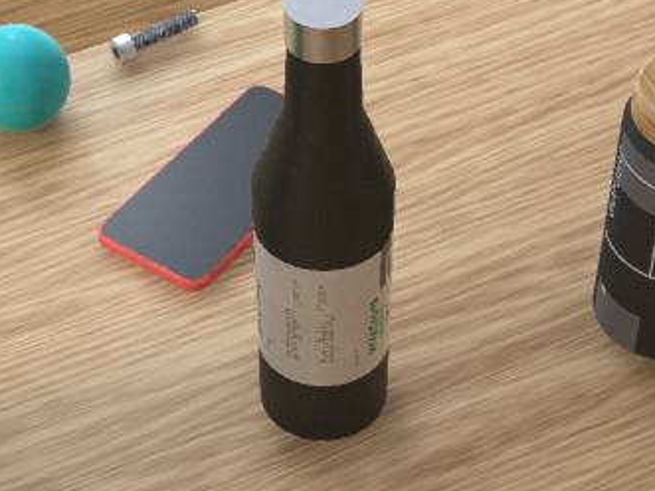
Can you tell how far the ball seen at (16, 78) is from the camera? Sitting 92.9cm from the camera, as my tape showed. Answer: 92.9cm
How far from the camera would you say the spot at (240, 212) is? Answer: 91.6cm
